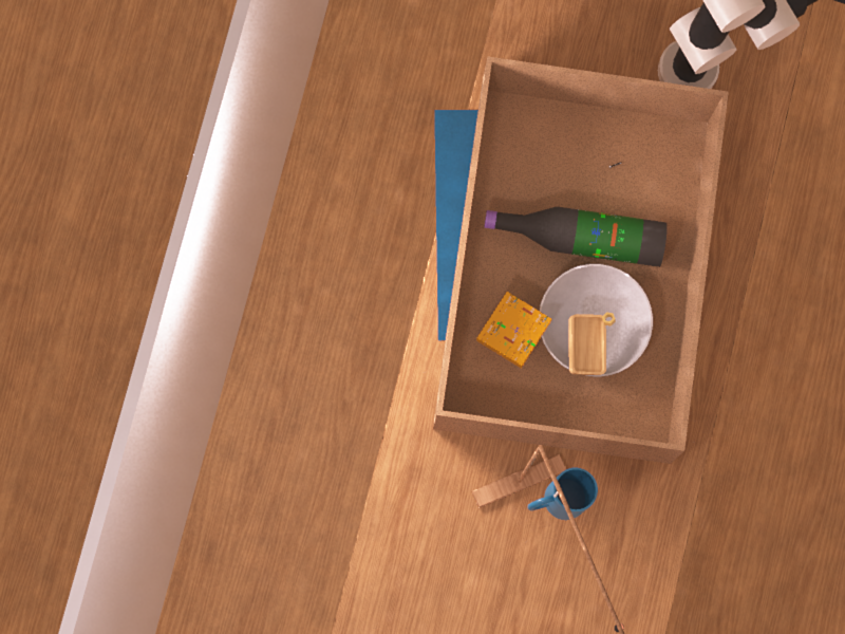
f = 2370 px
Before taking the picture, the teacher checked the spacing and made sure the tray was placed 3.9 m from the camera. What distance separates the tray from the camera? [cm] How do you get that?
Distance from the camera = 390.0 cm (as stated)
Answer: 390.0 cm
